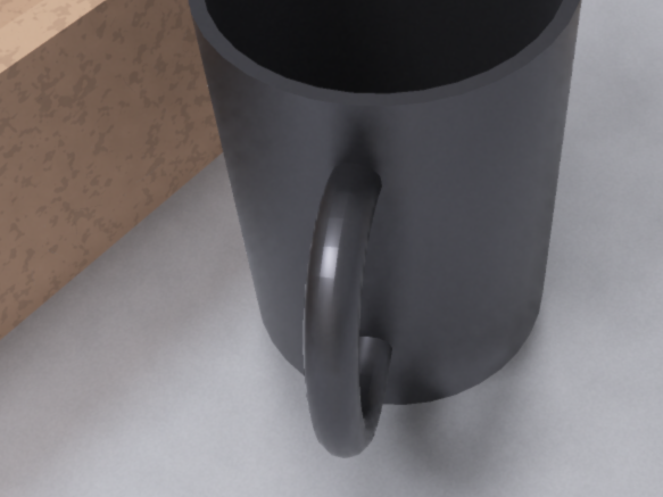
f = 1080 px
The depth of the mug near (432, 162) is 19.6cm.
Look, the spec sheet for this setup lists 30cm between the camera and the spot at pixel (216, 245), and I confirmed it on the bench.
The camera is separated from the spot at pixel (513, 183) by 21.1cm.
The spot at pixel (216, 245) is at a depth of 30cm.
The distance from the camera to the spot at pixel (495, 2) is 24.4cm.
